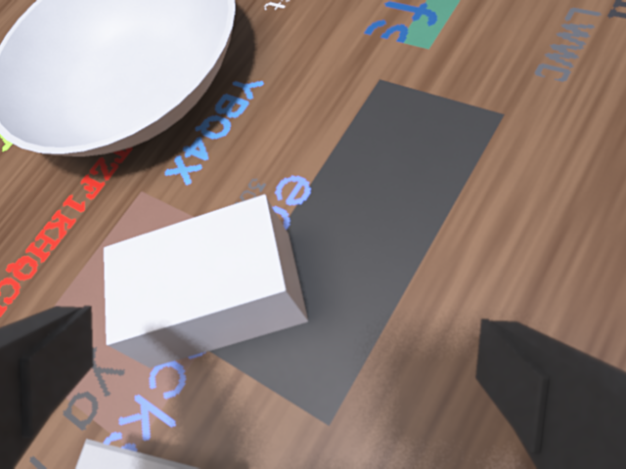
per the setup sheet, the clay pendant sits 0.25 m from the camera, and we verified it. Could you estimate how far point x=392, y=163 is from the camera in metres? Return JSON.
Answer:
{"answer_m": 0.23}
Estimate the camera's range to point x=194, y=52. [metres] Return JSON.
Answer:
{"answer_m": 0.28}
